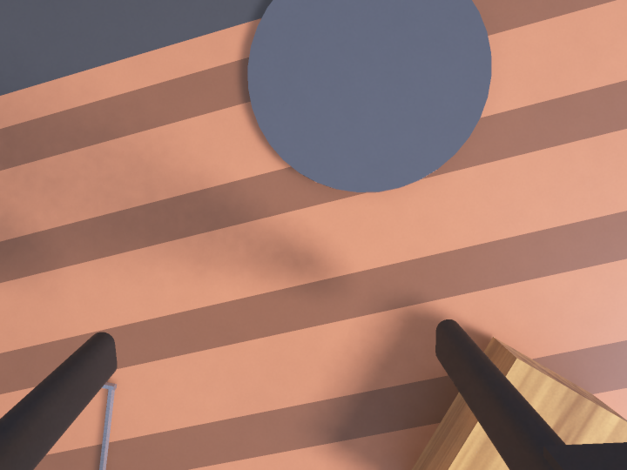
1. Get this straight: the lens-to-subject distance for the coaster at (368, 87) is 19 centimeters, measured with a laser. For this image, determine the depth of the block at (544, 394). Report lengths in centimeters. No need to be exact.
~16 centimeters
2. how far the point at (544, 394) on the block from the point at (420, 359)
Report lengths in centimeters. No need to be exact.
~5 centimeters
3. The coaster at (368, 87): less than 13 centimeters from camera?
no
